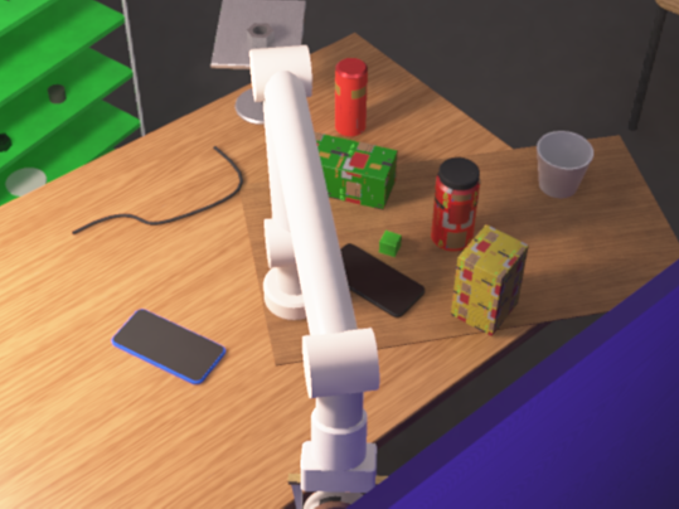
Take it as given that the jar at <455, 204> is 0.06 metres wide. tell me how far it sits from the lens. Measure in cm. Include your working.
True span ≈ 6.0 cm (from the question)
Endpoints: (433, 202), (476, 206)
Span in pixels = √((476 − 433)² + (206 − 202)²) = 43 px
Focal length ≈ 1160 px
Depth = focal length × true span / span in pixels = 1160 × 6.0 / 43 = 161.9 cm
